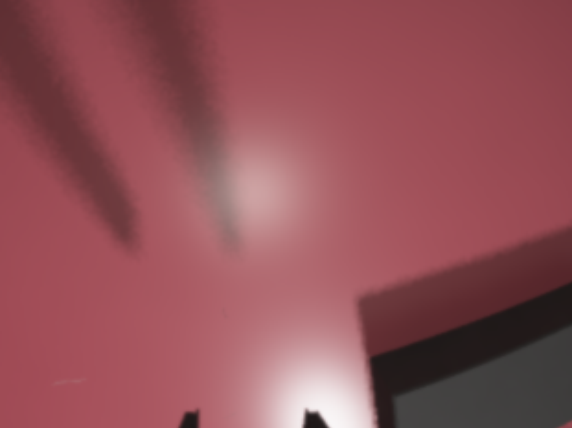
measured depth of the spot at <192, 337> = 12.4 cm
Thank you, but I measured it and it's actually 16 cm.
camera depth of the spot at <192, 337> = 16 cm
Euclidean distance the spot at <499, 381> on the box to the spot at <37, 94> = 20.7 cm
